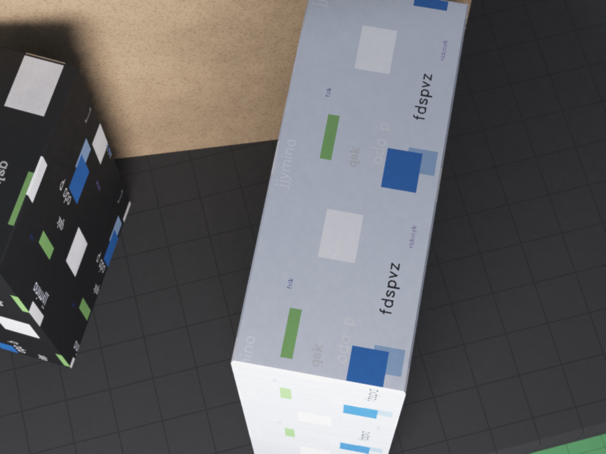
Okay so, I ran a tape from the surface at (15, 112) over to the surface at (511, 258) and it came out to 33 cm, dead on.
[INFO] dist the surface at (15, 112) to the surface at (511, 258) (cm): 33
